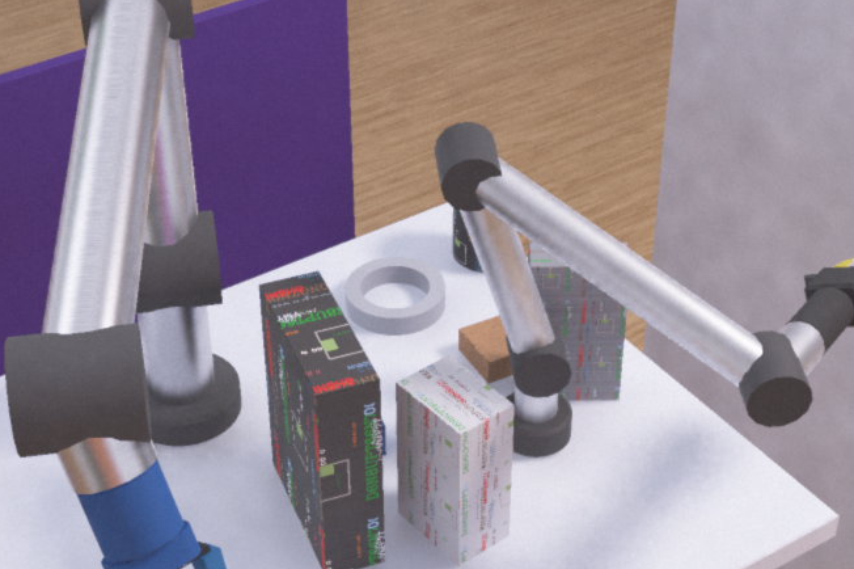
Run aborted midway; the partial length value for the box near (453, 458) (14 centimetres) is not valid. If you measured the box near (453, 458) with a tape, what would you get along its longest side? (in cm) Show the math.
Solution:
Depth ≈ 157.3 cm
Edges: (455, 359), (455, 561)
Size in the image = 561 - 359 = 202 px
Focal length ≈ 1730 px
True size = depth × size in the image / focal length = 157.3 × 202 / 1730 = 18.4 cm
